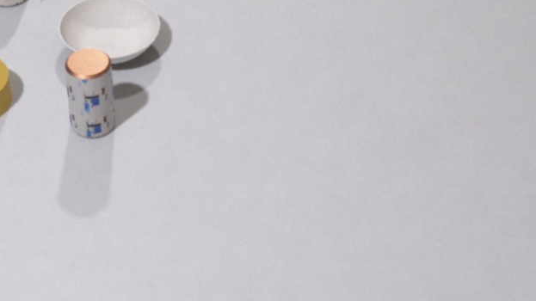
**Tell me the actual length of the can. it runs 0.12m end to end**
0.12m.

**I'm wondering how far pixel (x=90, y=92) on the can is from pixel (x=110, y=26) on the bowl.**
0.25m

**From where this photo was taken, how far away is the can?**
The depth is 1.33m.

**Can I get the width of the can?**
0.06m wide.

